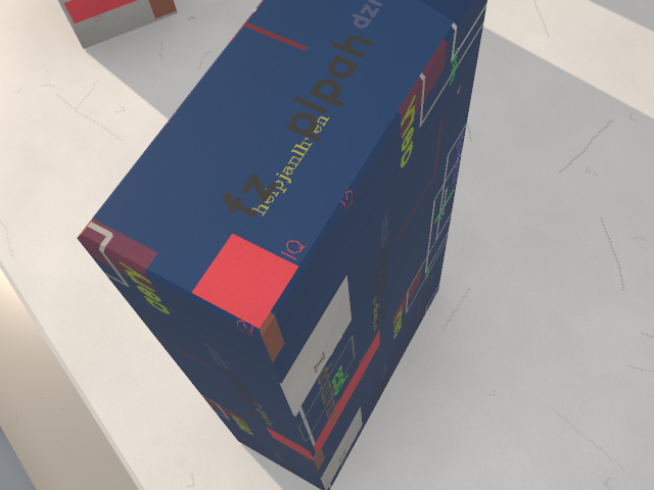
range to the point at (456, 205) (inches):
12.5
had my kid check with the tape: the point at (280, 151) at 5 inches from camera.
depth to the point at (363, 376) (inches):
8.4
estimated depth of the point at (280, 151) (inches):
5
